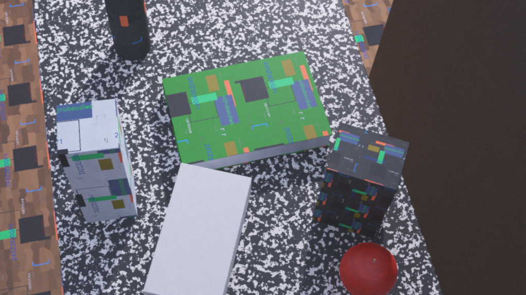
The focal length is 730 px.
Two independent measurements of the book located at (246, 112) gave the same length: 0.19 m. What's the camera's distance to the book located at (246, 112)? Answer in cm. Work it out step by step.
True size = 19.0 cm (your figure)
Opposite edges: (172, 127), (319, 96)
Size in the image = √((319 − 172)² + (127 − 96)²) = 150 px
Distance = focal length × true size ÷ size in the image = 730 × 19.0 ÷ 150 = 92.5 cm
